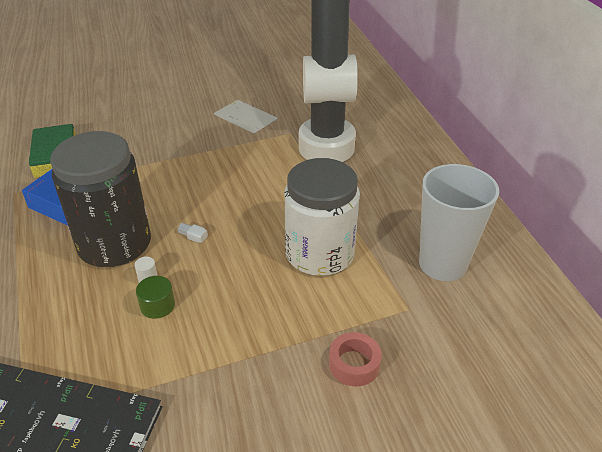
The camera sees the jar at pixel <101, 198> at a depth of 61.7 centimeters.
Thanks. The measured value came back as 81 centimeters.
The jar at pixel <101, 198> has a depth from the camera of 81 centimeters.
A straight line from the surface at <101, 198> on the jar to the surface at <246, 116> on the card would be 47.1 centimeters long.
